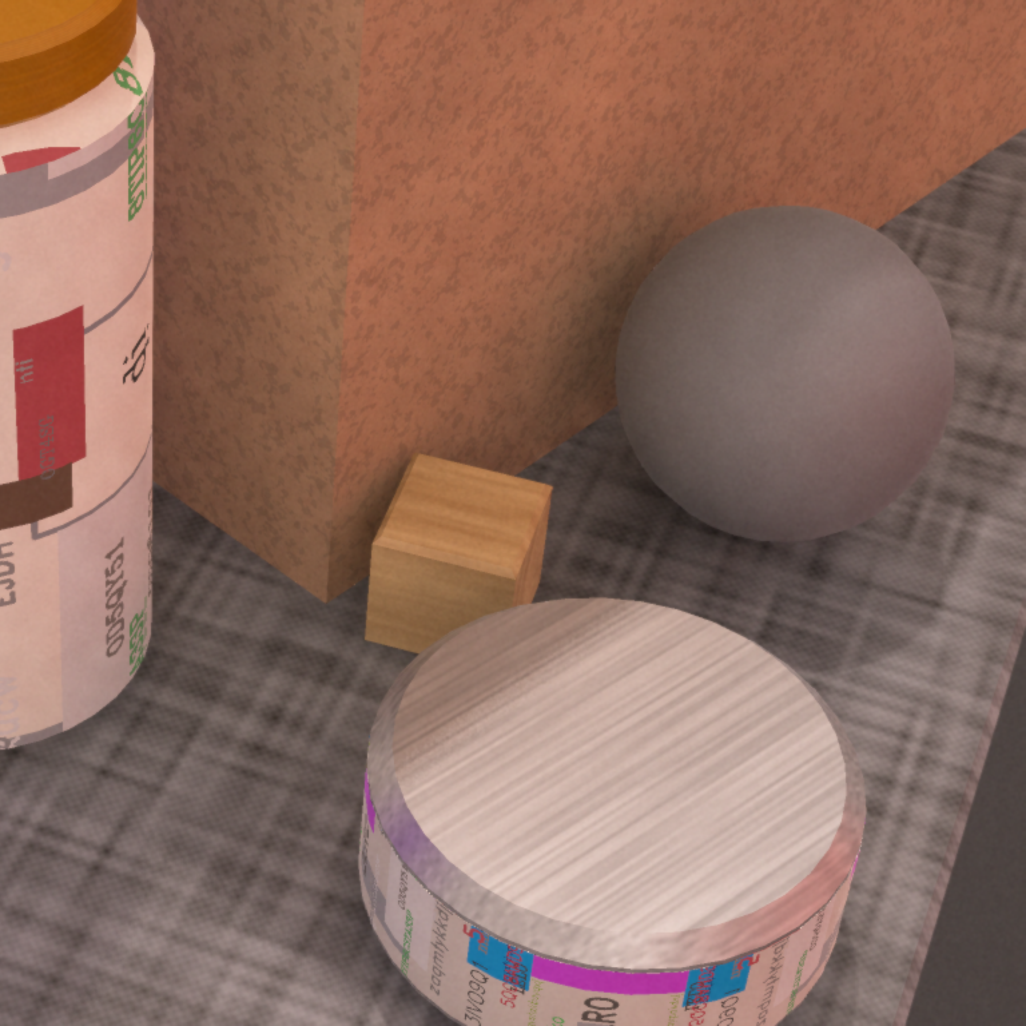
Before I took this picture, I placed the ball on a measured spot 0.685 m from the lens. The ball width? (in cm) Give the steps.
Distance from the camera ≈ 68.5 cm (as stated)
Edges: (615, 374), (954, 374)
Span in pixels = 954 − 615 = 339 px
Focal length ≈ 2750 px
Actual span = distance from the camera × span in pixels ÷ focal length = 68.5 × 339 ÷ 2750 = 8.4 cm
